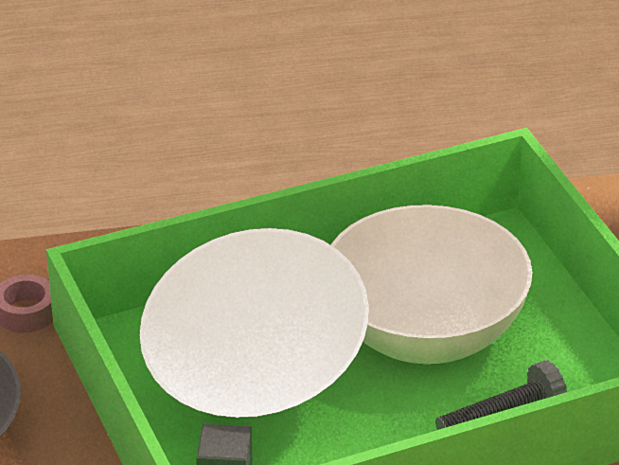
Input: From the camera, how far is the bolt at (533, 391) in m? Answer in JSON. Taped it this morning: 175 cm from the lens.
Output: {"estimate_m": 1.75}
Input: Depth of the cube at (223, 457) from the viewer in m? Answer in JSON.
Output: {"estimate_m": 1.68}
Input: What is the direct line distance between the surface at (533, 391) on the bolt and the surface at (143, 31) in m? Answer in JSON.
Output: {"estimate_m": 2.05}
